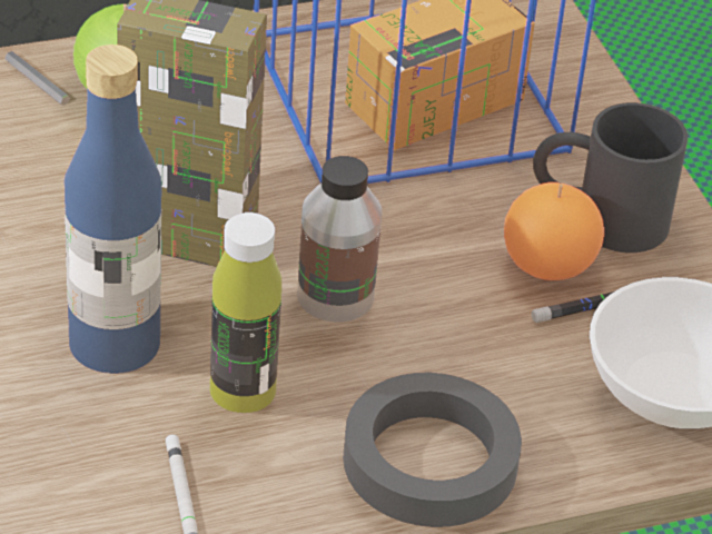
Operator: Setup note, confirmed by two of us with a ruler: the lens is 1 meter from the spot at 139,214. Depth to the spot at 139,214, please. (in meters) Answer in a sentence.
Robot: Measured from the camera, the spot at 139,214 is 1 meter away.
